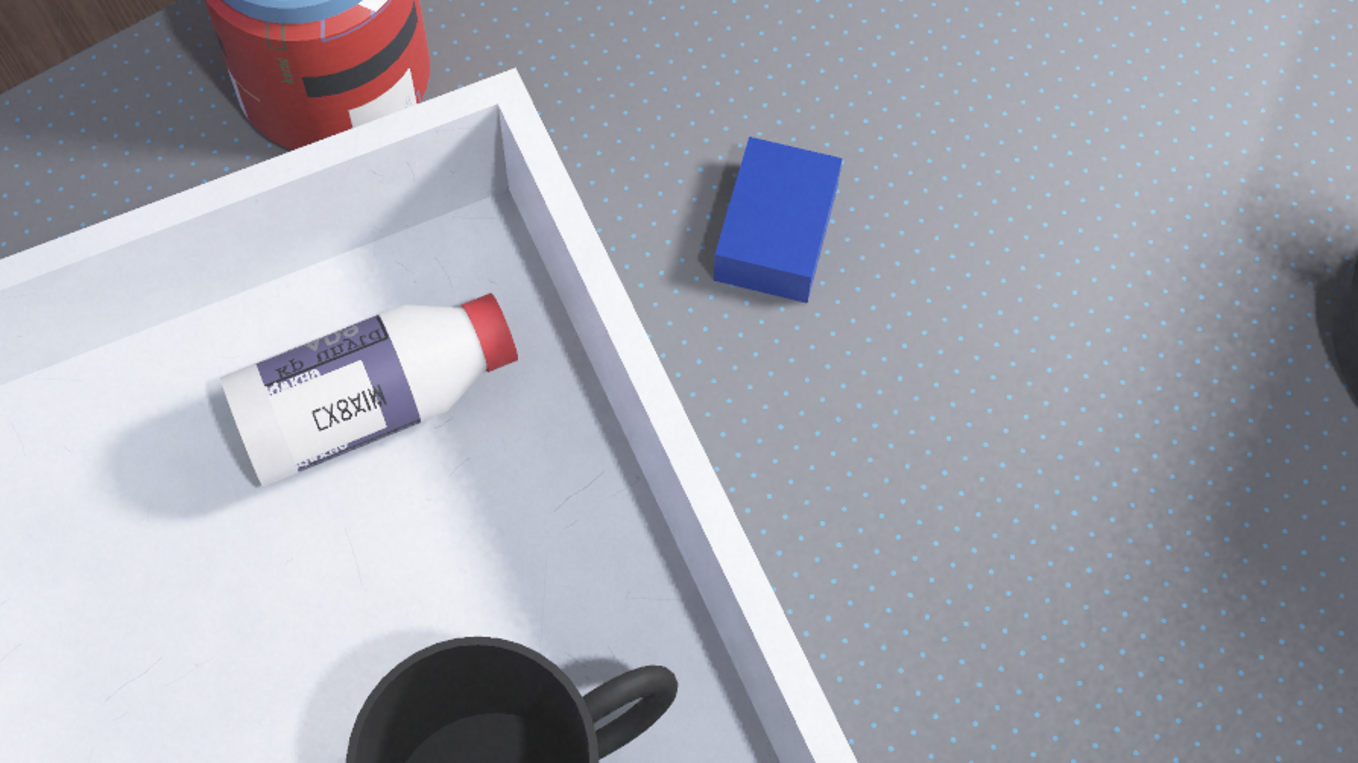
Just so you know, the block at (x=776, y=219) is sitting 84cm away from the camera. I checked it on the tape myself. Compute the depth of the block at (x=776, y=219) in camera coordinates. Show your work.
Distance: about 84.0 cm (given)
Answer: 84.0 cm
